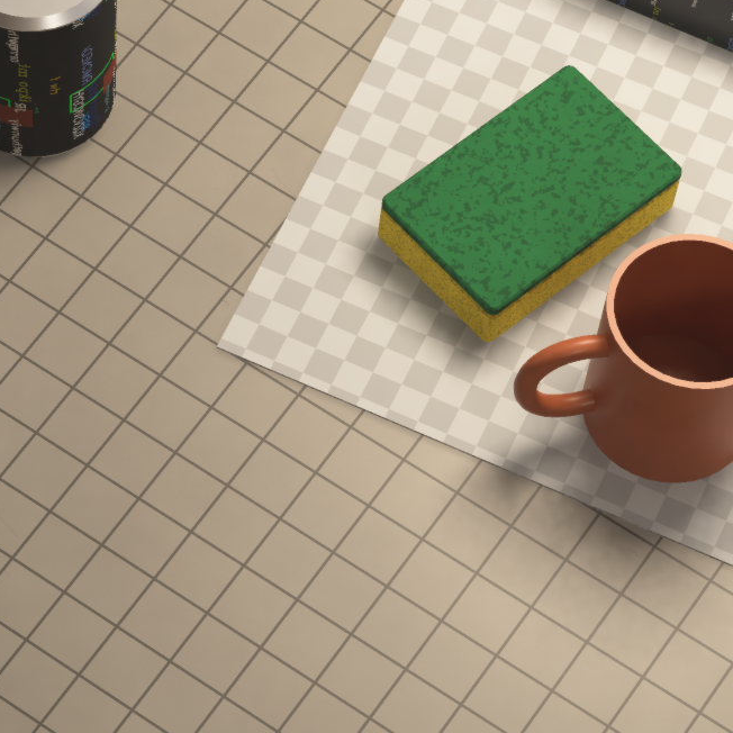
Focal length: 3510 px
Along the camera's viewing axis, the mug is 1.54 m out.
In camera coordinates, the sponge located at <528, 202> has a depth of 1.54 m.
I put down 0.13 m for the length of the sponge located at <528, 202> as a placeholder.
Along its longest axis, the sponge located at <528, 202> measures 0.12 m.
